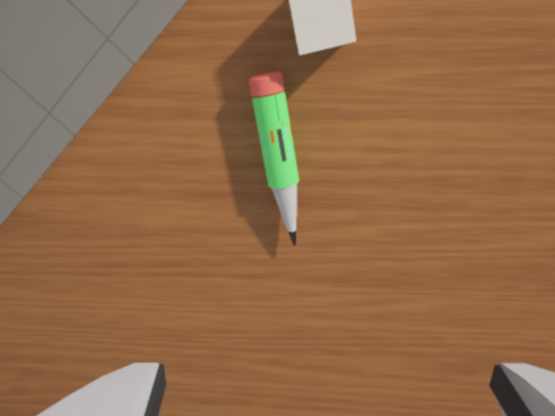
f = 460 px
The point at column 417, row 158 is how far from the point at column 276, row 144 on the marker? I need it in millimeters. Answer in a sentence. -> Going straight from the point at column 276, row 144 on the marker to the point at column 417, row 158 covers 79 mm.
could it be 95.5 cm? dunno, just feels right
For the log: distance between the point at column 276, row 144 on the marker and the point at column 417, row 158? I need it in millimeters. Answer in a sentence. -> Going straight from the point at column 276, row 144 on the marker to the point at column 417, row 158 covers 79 mm.
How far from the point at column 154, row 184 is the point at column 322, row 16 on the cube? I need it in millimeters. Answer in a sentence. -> A straight line from the point at column 322, row 16 on the cube to the point at column 154, row 184 would be 128 mm long.
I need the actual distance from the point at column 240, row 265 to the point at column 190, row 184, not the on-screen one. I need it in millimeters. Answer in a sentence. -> As the crow flies, the point at column 240, row 265 to the point at column 190, row 184 is 59 mm.
